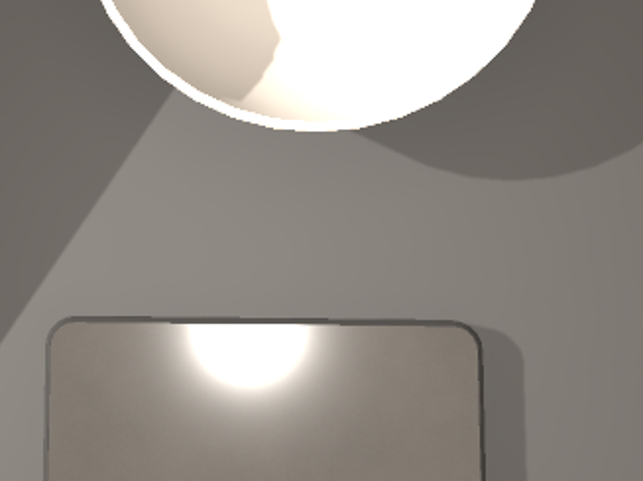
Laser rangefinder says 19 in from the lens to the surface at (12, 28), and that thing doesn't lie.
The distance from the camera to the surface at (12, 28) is 19 in.
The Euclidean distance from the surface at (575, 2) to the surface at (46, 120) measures 9.2 in.
